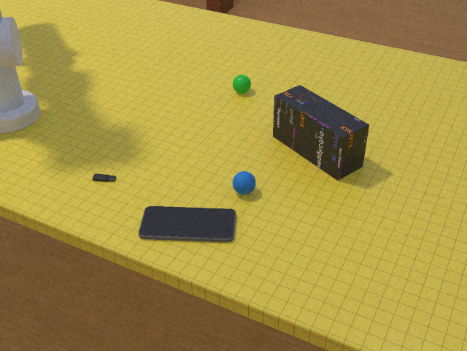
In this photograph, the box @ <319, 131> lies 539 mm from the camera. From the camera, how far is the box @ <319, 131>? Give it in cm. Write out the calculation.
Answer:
Depth = 53.9 cm, as given
There's nothing to calculate: the depth is 53.9 cm.
